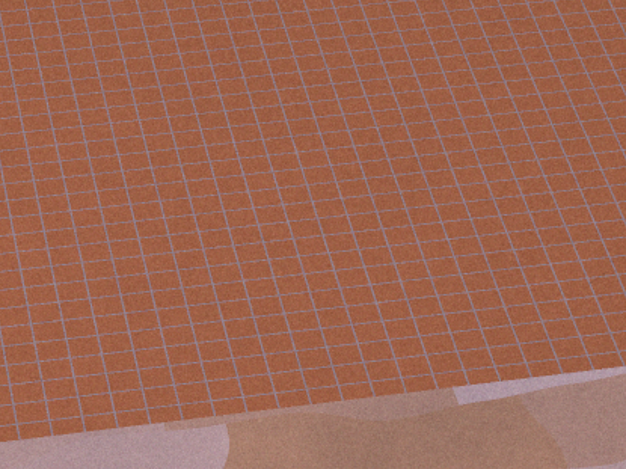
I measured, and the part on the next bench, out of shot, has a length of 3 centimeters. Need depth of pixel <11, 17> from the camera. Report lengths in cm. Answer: 239 centimeters
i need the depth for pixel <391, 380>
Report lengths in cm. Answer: 205 centimeters
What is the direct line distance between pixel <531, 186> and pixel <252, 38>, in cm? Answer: 26 centimeters
